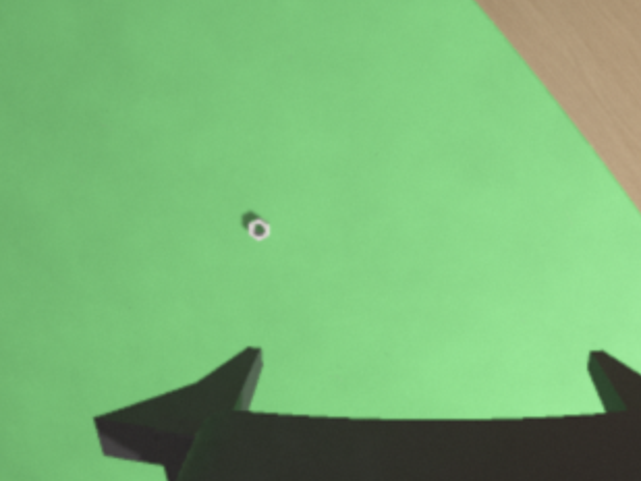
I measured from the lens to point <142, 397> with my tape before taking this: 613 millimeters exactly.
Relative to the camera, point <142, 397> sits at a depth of 613 millimeters.
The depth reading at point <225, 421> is 146 millimeters.
